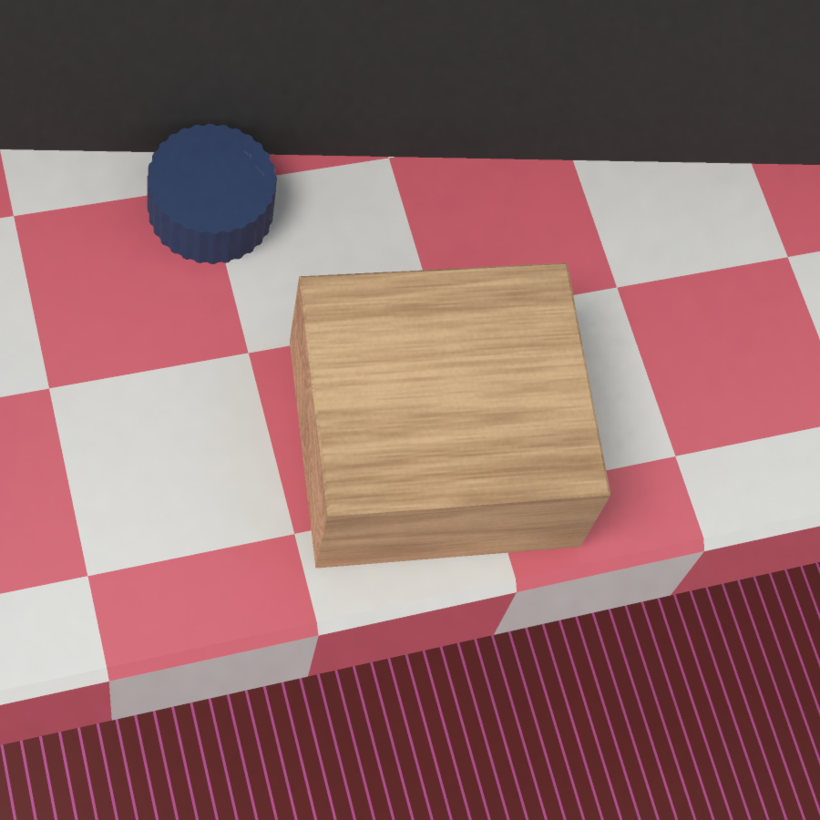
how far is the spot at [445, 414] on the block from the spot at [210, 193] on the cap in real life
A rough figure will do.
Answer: 7 centimetres.
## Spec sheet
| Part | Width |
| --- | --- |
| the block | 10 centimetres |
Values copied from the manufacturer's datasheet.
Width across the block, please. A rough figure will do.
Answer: 10 centimetres.
